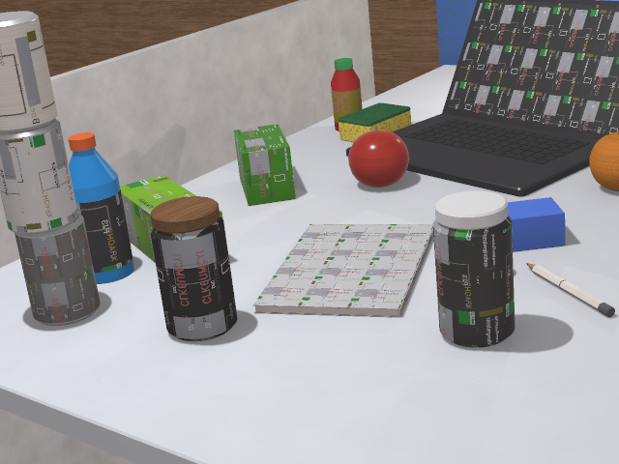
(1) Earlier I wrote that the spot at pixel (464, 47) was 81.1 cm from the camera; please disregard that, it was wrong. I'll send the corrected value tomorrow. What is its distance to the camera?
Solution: 171.2 cm
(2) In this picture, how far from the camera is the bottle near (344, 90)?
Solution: 168.7 cm
